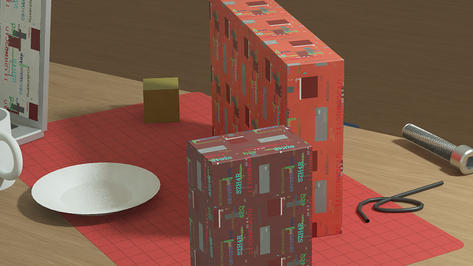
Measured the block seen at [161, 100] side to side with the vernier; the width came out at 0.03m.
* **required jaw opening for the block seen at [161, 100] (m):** 0.03
